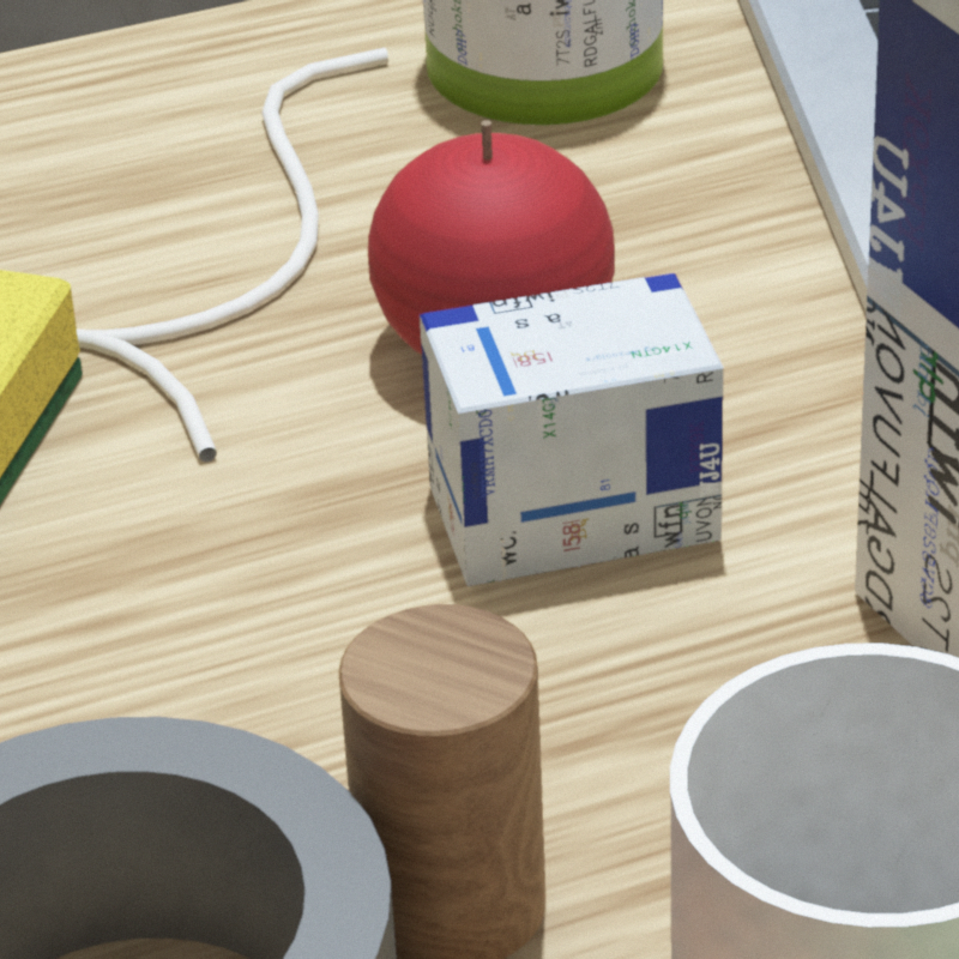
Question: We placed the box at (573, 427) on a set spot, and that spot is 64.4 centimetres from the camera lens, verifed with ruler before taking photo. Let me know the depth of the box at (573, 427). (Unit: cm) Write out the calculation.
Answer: Distance = 64.4 cm, as given
Answer: 64.4 cm
